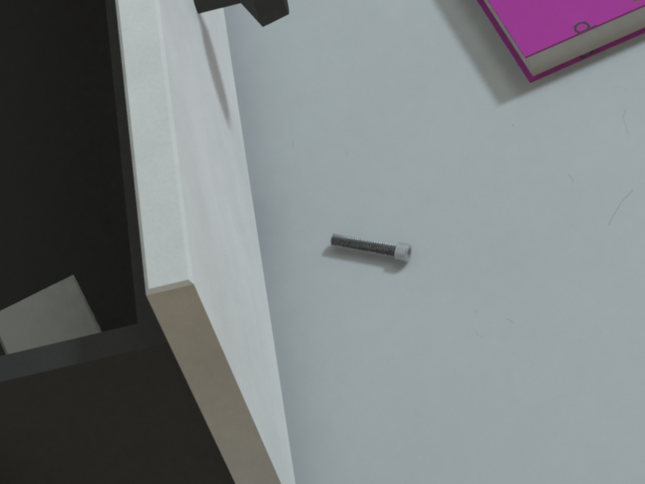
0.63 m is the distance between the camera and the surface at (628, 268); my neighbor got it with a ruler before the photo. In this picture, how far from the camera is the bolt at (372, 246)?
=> about 0.65 m
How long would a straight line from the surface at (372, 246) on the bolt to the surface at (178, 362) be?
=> about 0.159 m
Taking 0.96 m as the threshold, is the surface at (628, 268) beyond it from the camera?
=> no
